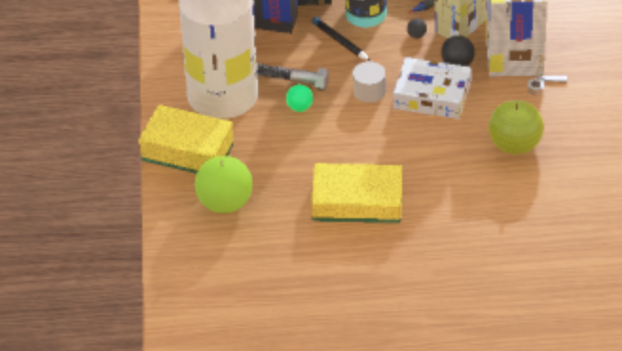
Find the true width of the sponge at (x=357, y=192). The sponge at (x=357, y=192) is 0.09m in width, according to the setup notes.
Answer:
0.09m
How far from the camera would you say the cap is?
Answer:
3.97m
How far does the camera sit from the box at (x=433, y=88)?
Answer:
3.96m
